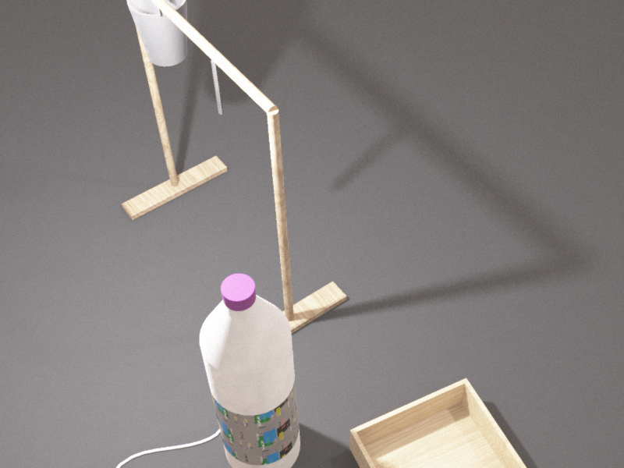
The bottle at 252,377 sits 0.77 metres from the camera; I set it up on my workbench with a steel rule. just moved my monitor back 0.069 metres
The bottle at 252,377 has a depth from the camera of 0.77 metres.
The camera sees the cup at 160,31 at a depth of 0.941 metres.
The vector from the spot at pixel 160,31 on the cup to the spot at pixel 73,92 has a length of 0.461 metres.
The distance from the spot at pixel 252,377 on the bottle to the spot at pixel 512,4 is 0.954 metres.
